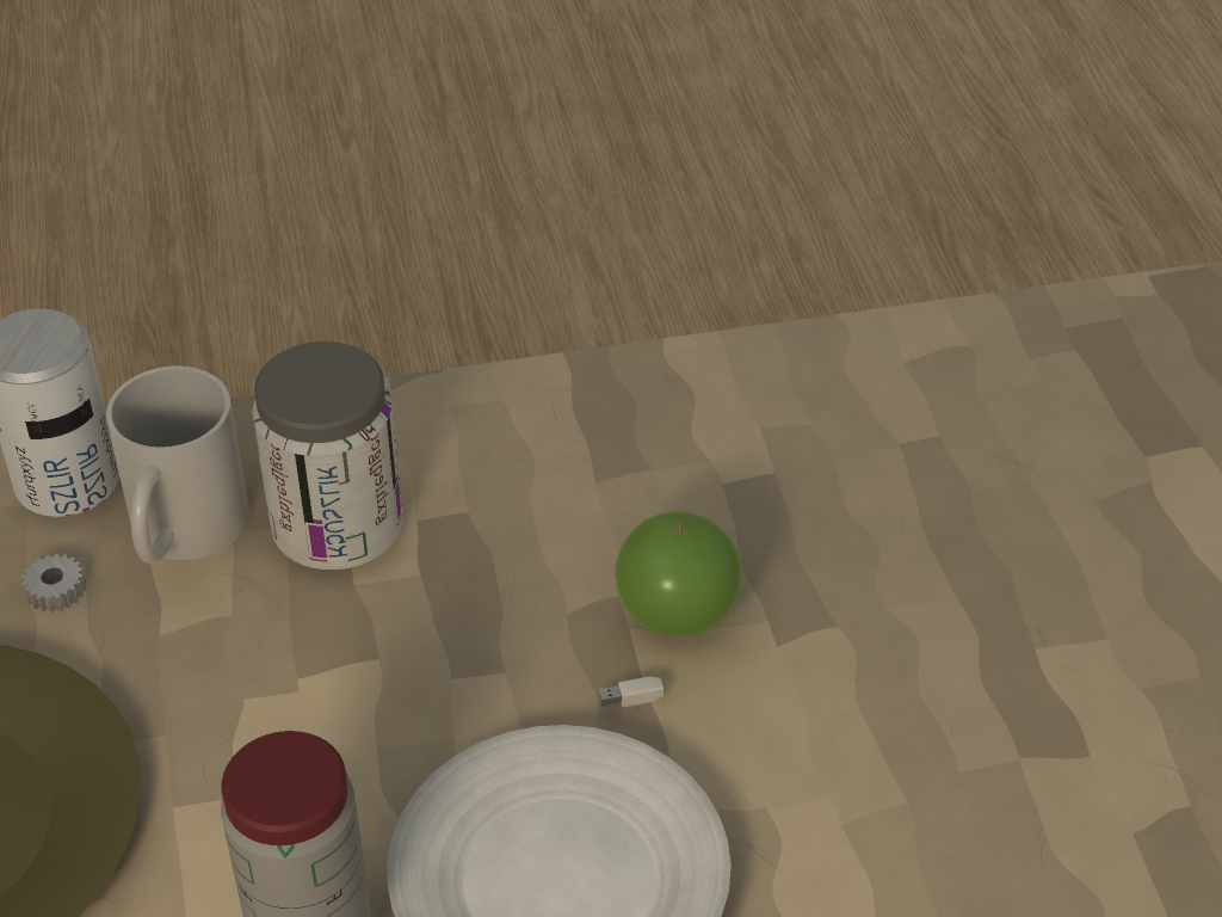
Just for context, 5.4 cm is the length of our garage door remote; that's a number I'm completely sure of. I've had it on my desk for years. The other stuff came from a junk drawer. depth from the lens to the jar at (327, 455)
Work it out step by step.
Real size ~ 13.8 cm
Edges: (312, 343), (344, 567)
Size in the image = sqrt((344 - 312)**2 + (567 - 343)**2) = 226 px
Focal length ~ 2070 px
Depth = focal length * real size / size in the image = 2070 * 13.8 / 226 = 126.4 cm
